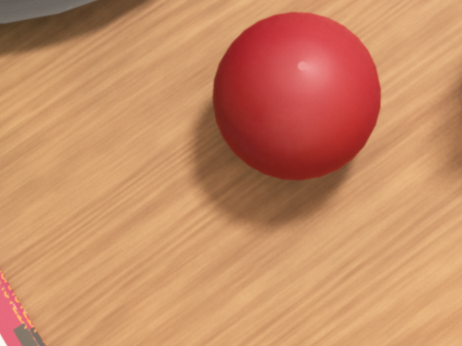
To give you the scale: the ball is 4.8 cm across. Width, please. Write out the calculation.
Physical span: about 4.8 cm (your figure)
No estimate is needed, so the answer is 4.8 cm.
